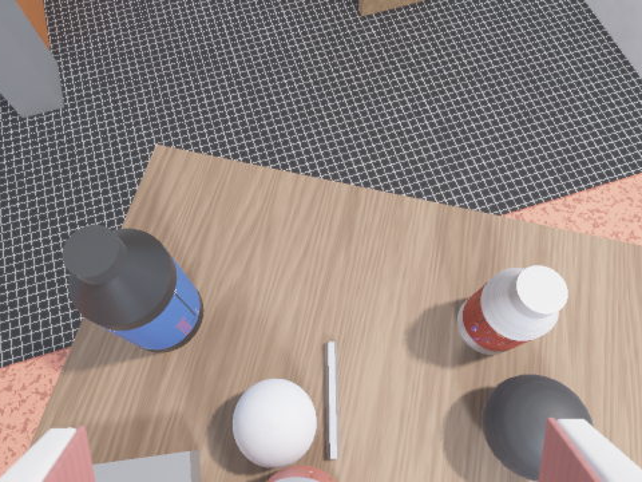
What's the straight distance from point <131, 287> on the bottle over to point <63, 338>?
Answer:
110.4 cm
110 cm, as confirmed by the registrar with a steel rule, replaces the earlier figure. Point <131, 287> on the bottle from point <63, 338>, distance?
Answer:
110 cm
